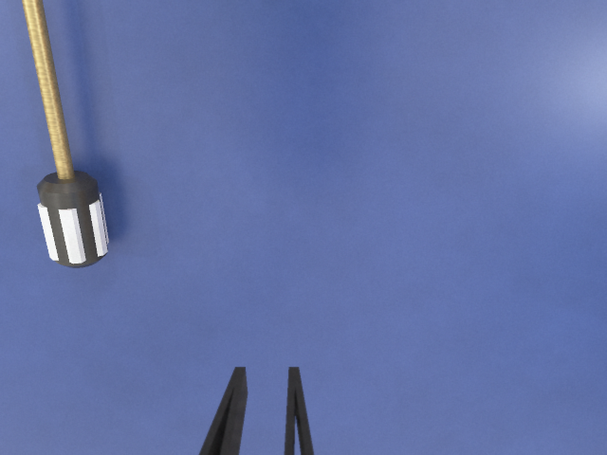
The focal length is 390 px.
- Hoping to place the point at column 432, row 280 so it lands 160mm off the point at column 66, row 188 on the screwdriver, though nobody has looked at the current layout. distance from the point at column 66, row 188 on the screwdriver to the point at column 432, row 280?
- The distance is about 171mm.
